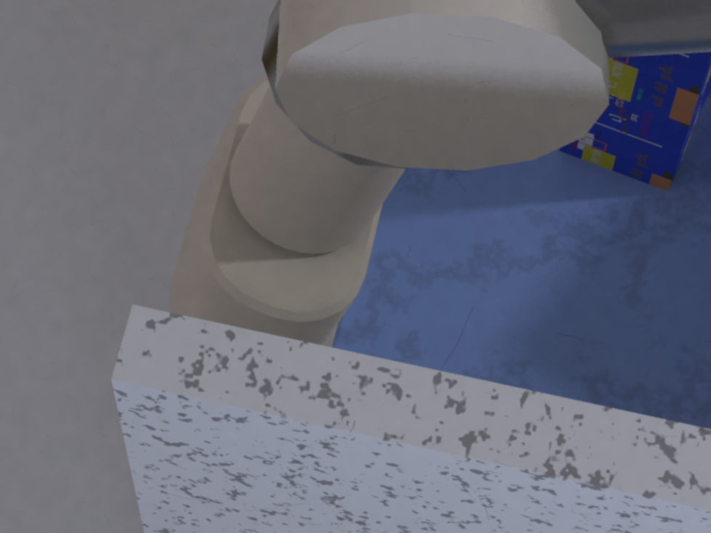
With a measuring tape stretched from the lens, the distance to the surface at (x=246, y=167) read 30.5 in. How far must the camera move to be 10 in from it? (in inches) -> 20.5 in
